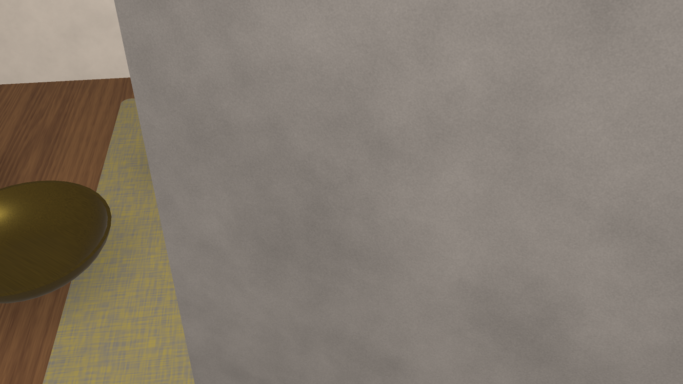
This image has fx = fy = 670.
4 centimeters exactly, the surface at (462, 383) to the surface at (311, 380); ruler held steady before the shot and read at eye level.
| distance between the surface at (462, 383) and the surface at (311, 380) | 4 centimeters |
